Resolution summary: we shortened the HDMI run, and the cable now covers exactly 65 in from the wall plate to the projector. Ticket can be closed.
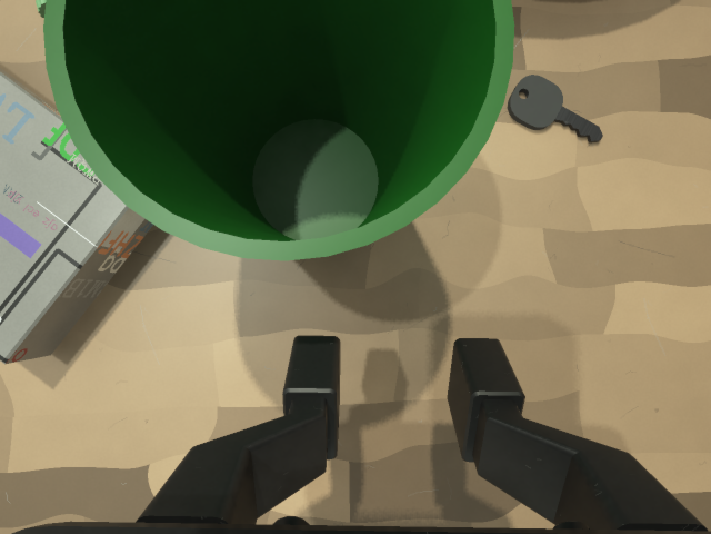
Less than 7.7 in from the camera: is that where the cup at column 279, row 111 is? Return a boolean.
true
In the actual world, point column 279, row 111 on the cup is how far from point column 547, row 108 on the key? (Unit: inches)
approx. 4 in
